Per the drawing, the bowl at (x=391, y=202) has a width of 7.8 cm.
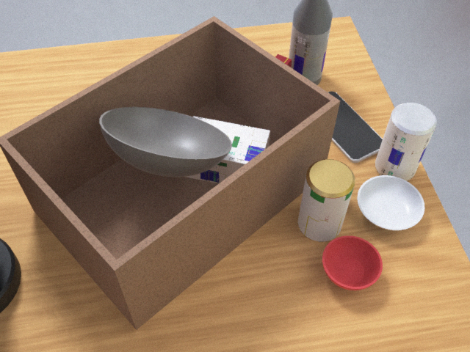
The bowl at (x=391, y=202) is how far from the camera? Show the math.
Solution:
Physical size ≈ 7.8 cm (as stated)
Edge pixels: (358, 202), (424, 202)
Size in the image = 424 − 358 = 66 px
Focal length ≈ 540 px
Distance from the camera = focal length × physical size / size in the image = 540 × 7.8 / 66 = 63.8 cm
